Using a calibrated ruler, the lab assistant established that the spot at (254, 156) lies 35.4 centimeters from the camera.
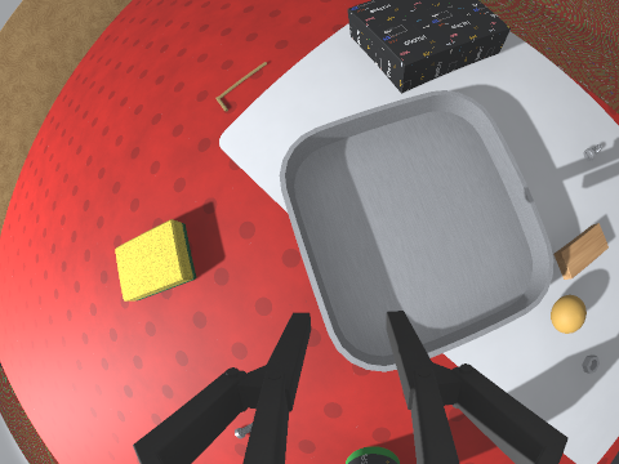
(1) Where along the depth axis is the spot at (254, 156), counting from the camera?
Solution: 35.4 centimeters.
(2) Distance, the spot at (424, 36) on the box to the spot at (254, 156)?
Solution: Approximately 25.7 centimeters.
